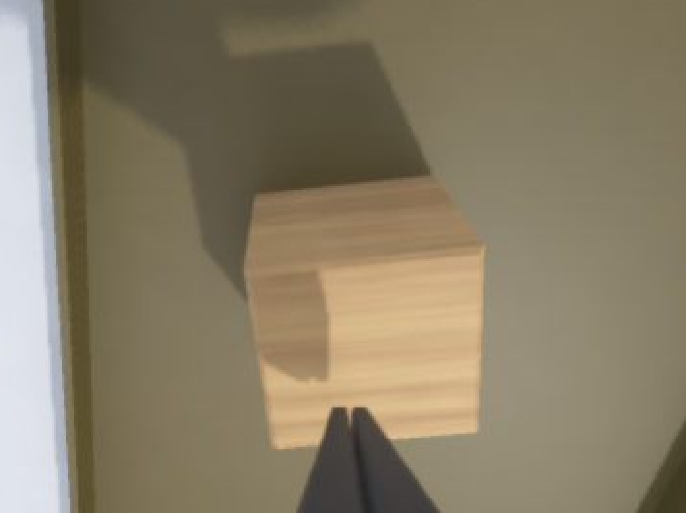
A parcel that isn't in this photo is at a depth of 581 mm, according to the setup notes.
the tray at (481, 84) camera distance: 147 mm
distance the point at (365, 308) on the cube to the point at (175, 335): 76 mm
